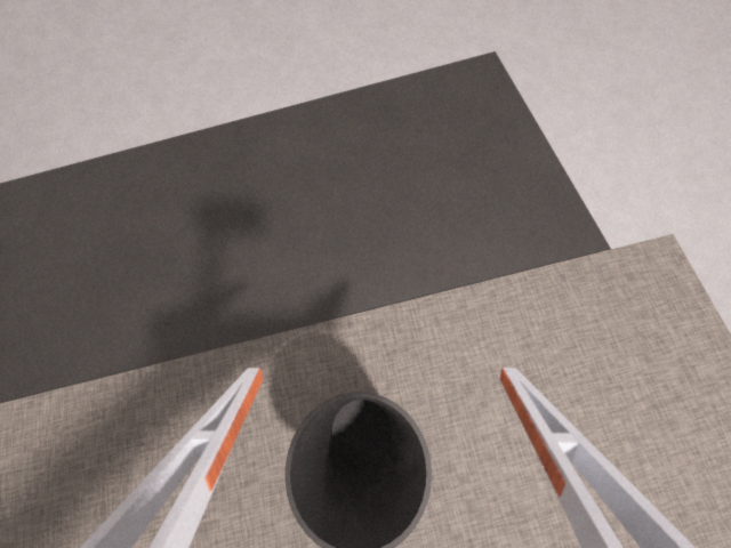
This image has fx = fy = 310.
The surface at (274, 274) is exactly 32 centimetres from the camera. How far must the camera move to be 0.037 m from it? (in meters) That would be 0.283 m.
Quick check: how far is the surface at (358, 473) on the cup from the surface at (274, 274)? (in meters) Straight line: 0.197 m.
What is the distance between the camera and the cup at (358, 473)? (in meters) Depth: 0.251 m.
